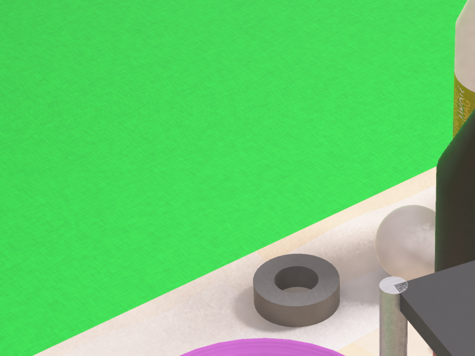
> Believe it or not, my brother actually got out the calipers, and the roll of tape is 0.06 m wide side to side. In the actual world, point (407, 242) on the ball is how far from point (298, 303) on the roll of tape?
0.09 m
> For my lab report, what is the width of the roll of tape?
0.06 m
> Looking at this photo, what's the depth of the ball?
1.46 m
